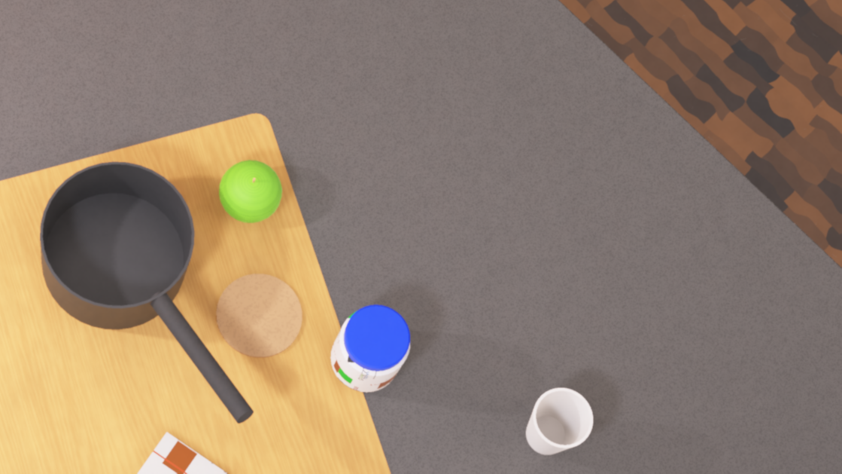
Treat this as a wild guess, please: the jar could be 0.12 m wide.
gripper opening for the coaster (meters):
0.1
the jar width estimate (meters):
0.08
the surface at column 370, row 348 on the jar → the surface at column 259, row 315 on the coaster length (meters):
0.16
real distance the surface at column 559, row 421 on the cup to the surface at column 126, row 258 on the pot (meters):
0.53
